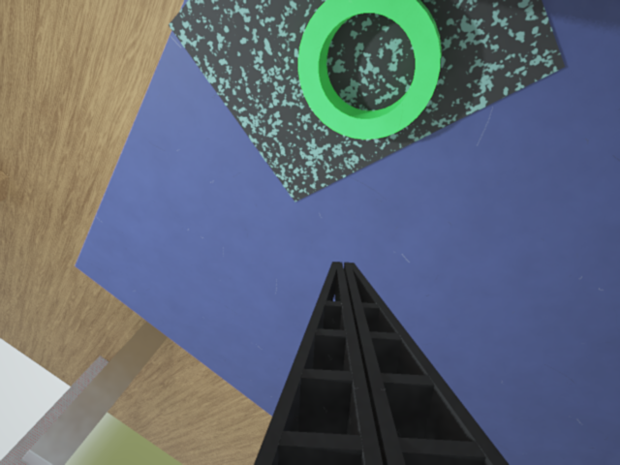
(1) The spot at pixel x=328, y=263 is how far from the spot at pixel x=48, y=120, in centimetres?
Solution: 175.5
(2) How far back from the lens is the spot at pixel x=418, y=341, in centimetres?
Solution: 45.7
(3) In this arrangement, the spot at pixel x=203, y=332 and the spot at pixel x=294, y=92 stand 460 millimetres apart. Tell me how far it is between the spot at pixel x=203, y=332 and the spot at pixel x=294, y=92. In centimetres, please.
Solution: 46
